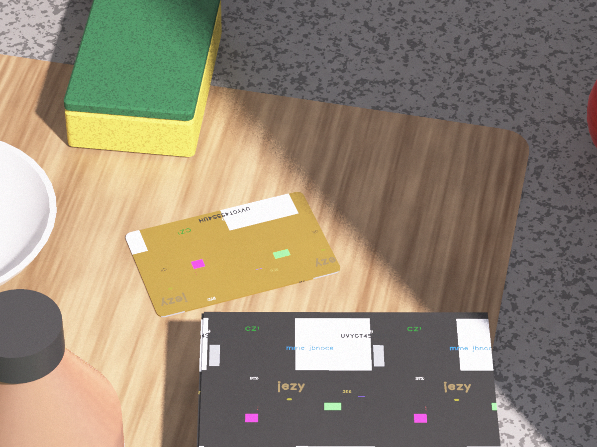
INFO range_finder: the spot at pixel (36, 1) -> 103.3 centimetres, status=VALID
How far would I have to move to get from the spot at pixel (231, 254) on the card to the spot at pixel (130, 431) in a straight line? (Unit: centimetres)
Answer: Around 10.9 centimetres.
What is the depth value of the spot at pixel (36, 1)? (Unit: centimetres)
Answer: 103.3 centimetres.
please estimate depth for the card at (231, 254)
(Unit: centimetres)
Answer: Around 90.8 centimetres.
